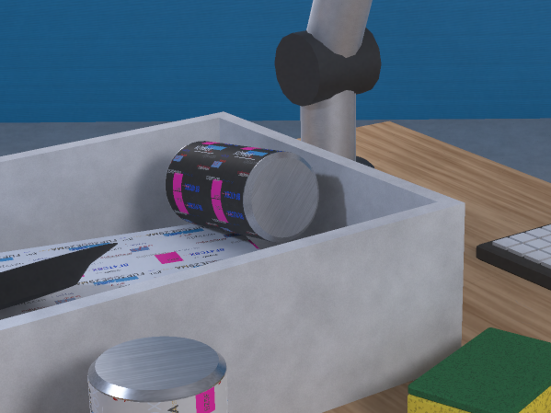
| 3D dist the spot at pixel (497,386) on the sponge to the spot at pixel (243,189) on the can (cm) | 24 |
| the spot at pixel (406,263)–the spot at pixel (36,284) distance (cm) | 25 |
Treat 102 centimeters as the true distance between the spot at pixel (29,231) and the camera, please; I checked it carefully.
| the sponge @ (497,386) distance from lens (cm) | 82 |
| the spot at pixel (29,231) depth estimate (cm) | 102 |
